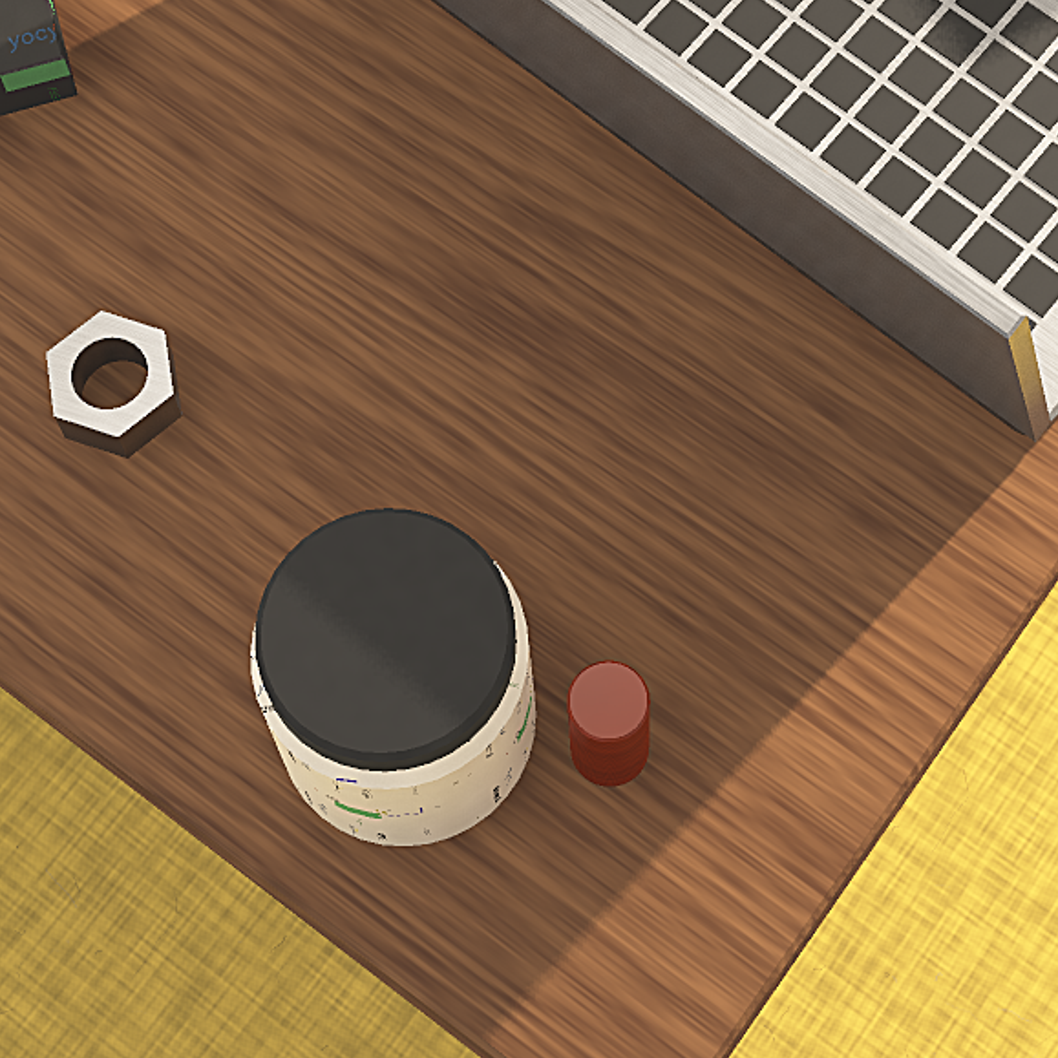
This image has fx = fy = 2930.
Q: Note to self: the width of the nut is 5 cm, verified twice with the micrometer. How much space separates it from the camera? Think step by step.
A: True size ≈ 5.0 cm (from the question)
Opposite edges: (52, 393), (173, 376)
Apparent size = sqrt((173 - 52)^2 + (393 - 376)^2) = 122 px
Depth = focal length * true size / apparent size = 2930 * 5.0 / 122 = 120.1 cm
